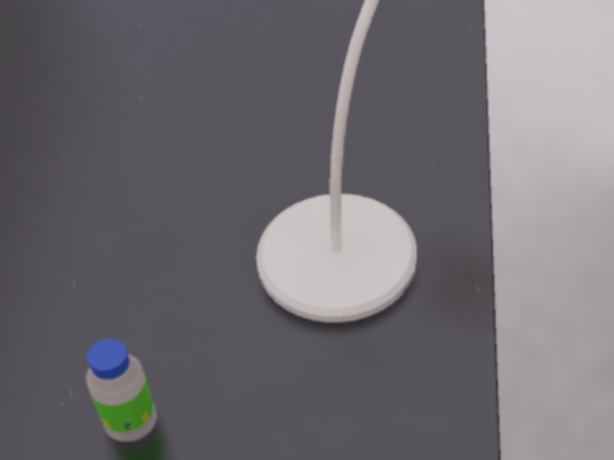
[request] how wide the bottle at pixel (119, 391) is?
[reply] Around 4.3 centimeters.
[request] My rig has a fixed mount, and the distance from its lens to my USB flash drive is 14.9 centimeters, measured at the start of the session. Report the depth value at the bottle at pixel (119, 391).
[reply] Around 89.5 centimeters.
